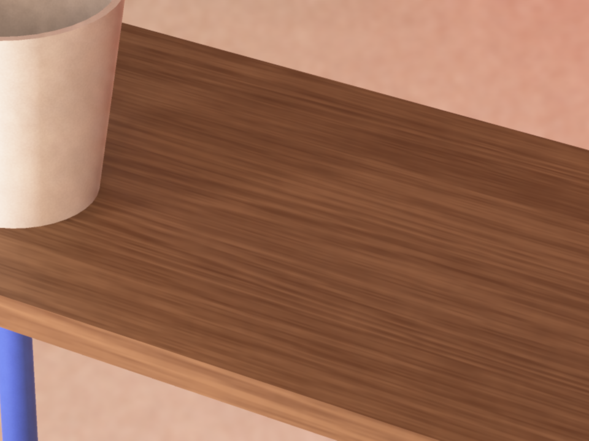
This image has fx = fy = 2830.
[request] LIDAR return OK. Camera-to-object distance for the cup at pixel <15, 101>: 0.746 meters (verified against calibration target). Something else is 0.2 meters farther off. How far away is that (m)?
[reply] 0.946 meters
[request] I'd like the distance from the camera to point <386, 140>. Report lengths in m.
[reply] ~0.816 meters
